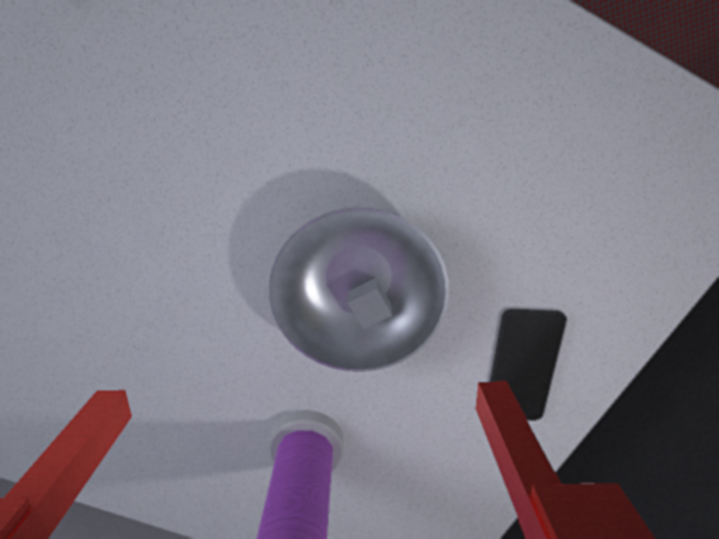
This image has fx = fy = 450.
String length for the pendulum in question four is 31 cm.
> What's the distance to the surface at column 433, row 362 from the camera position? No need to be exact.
approximately 51 cm
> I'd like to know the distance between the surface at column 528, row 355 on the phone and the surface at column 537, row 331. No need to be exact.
approximately 3 cm
